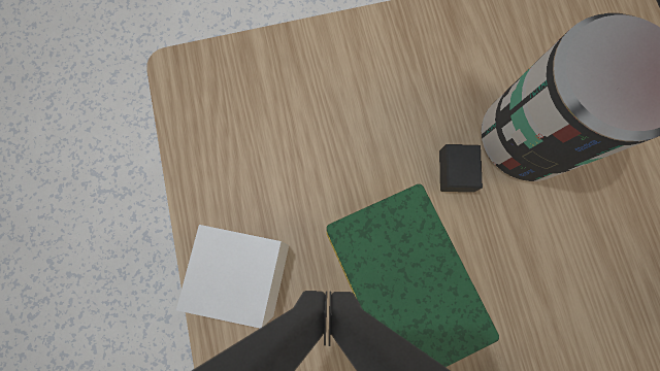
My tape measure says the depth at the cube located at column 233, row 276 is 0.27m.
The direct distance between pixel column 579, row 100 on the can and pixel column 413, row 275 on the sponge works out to 0.153m.
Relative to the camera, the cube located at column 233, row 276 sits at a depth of 0.27m.
